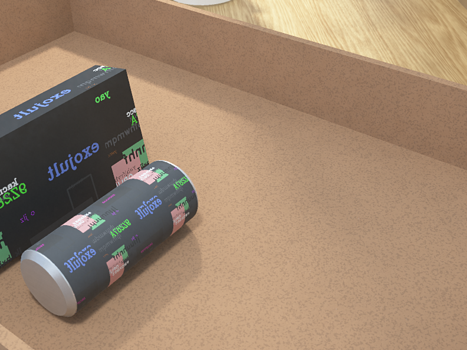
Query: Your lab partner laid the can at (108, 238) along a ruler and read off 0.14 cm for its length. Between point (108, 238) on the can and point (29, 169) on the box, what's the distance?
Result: Around 0.09 meters
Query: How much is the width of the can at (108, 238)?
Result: Around 0.05 meters
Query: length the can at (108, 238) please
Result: Roughly 0.14 meters. The 0.14 cm figure must have the wrong number or unit.
